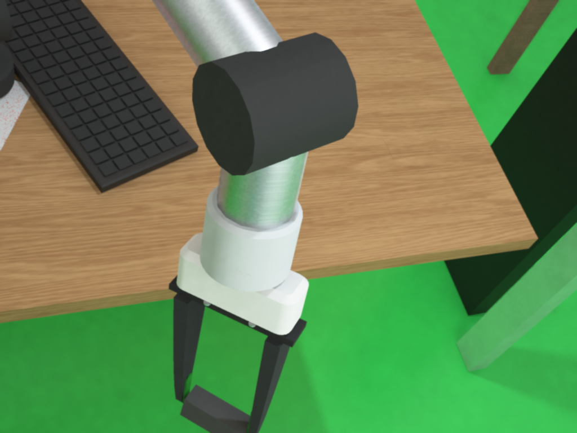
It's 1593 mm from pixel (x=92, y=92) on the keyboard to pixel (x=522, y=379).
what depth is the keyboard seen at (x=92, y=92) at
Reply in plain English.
1067 mm from the camera.
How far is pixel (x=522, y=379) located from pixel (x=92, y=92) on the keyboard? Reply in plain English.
It comes to 1593 mm.
